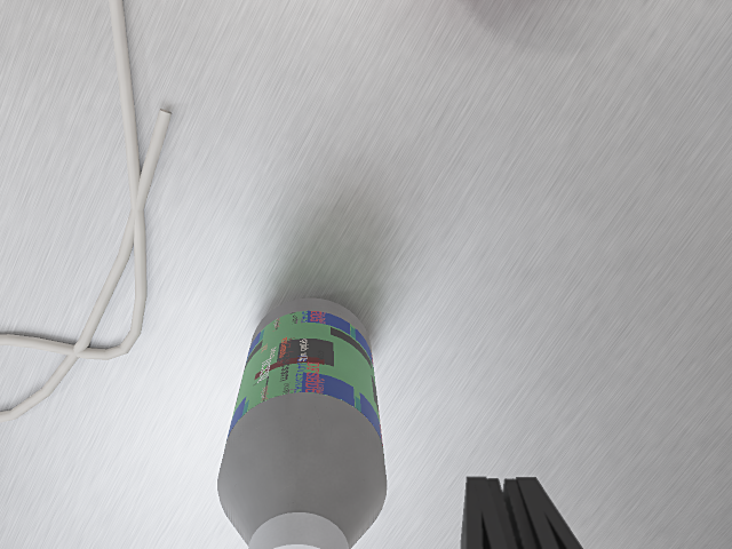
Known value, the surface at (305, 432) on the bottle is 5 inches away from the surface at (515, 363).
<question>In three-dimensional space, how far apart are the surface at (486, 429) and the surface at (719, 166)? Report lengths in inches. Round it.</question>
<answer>6 inches</answer>
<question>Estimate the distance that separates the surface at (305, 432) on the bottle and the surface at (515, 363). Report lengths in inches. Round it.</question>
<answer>5 inches</answer>
